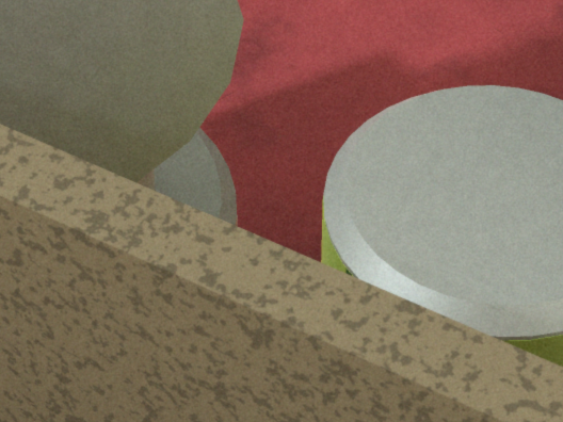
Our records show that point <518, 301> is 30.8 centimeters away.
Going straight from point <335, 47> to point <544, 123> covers 20.5 centimeters.
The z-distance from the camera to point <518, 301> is 30.8 centimeters.
